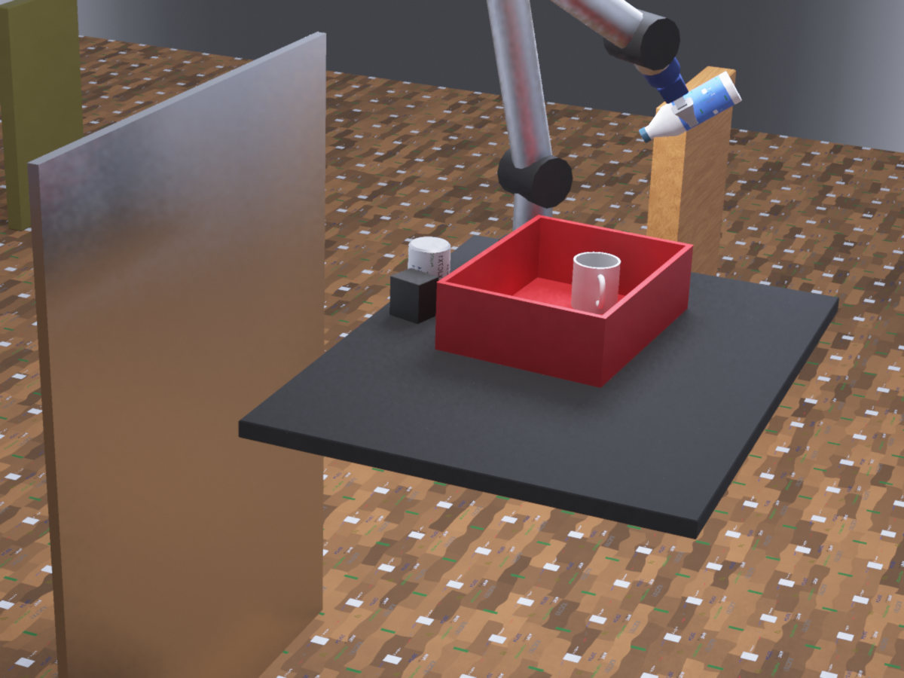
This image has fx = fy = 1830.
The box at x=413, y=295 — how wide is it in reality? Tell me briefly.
0.08m wide.
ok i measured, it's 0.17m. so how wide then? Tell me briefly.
No need to estimate: it's 0.17m.
